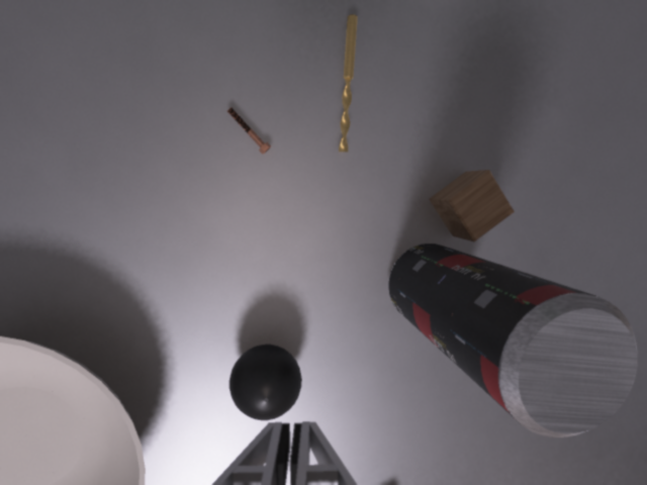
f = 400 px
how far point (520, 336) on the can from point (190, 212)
Going straight from point (520, 336) on the can to point (190, 212) covers 186 millimetres.

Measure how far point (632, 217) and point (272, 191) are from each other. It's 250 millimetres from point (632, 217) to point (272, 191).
A straight line from point (632, 217) to point (272, 191) would be 250 millimetres long.

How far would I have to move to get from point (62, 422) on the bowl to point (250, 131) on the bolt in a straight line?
A string stretched from point (62, 422) on the bowl to point (250, 131) on the bolt would measure 205 millimetres.

